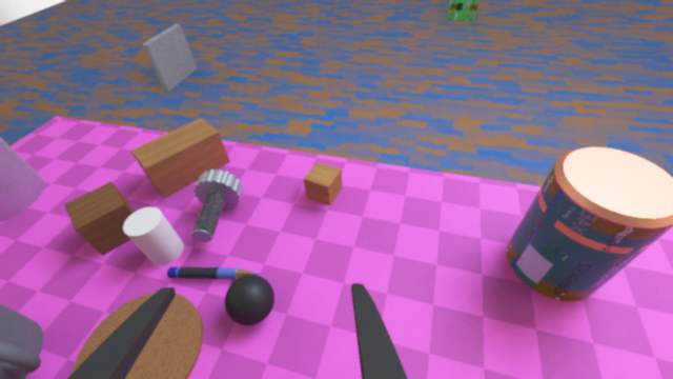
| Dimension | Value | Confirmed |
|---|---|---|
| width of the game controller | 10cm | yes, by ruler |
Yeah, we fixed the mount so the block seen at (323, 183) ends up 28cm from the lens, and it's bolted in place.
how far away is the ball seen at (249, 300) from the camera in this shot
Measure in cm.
About 20.4cm.

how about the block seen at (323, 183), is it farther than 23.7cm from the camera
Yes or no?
Yes.

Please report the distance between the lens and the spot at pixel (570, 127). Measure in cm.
About 144.1cm.

